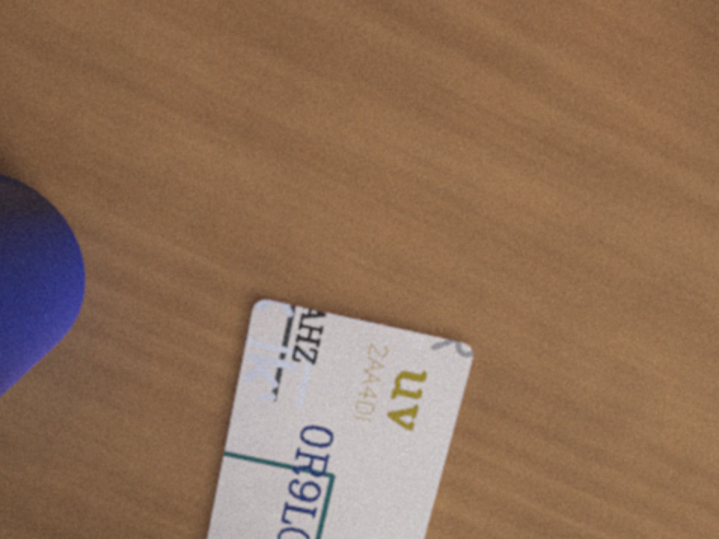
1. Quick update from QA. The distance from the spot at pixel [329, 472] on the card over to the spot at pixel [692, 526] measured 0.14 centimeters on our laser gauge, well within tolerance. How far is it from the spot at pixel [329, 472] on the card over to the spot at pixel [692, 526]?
Roughly 9.5 centimeters. The 0.14 centimeters figure must have the wrong number or unit.
